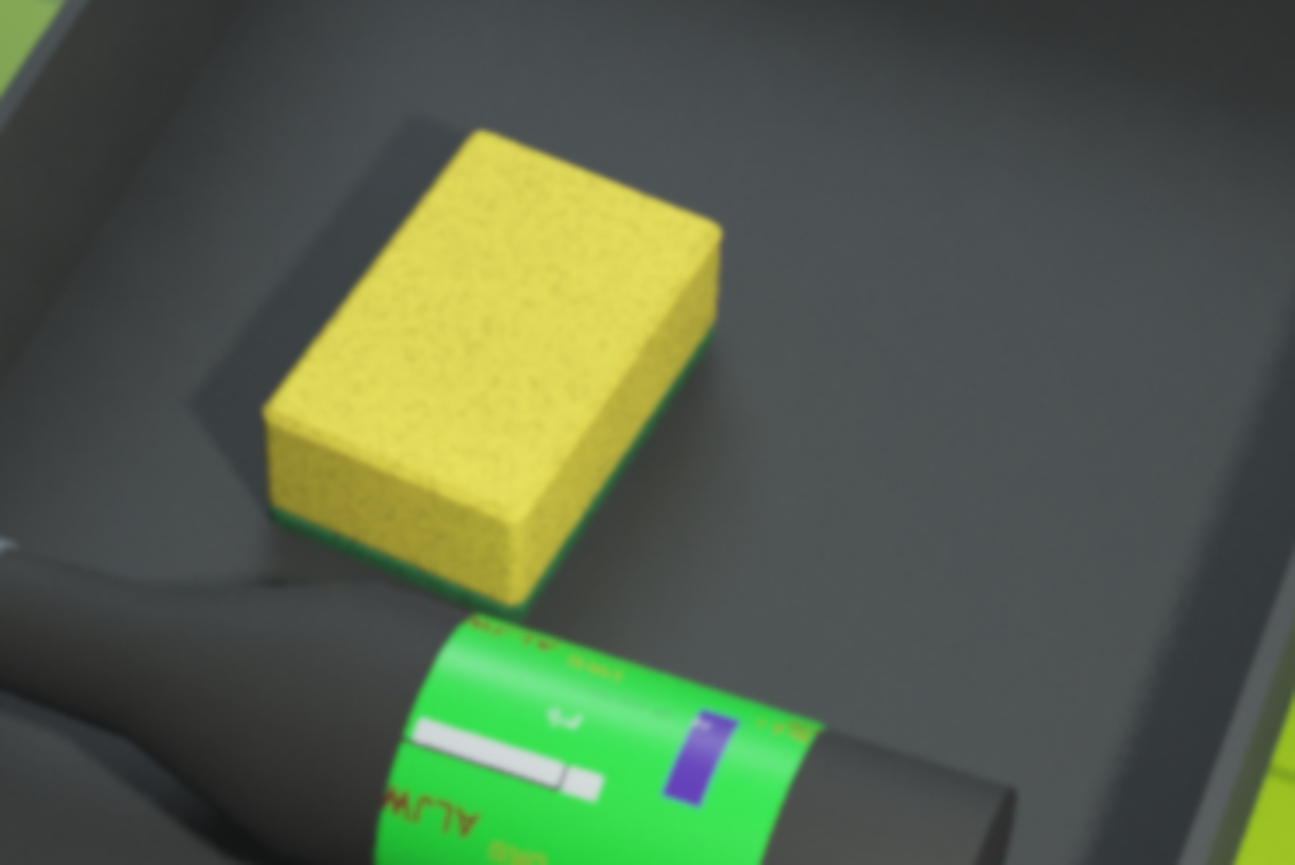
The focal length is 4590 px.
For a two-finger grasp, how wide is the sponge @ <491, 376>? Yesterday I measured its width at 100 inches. That 100 inches doesn't fit this picture. I'd estimate 2.8 inches.
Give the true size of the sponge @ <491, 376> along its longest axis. About 4 inches, I think.
